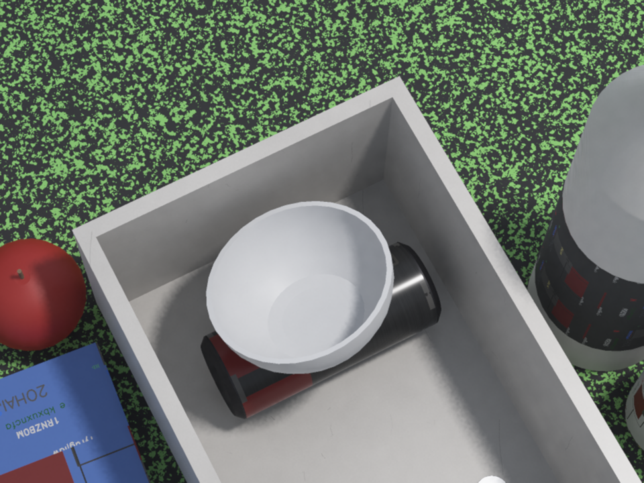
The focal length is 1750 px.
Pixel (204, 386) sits 1031 mm from the camera.
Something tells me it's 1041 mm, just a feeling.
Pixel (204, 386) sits 1031 mm from the camera.
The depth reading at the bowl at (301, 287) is 996 mm.
